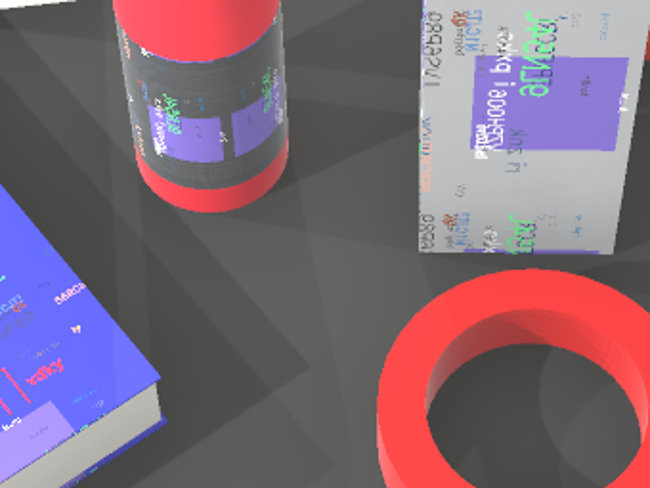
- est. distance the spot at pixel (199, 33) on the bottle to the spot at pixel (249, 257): 11 centimeters
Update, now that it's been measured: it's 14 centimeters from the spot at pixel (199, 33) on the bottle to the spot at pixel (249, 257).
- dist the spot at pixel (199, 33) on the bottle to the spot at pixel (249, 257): 14 centimeters
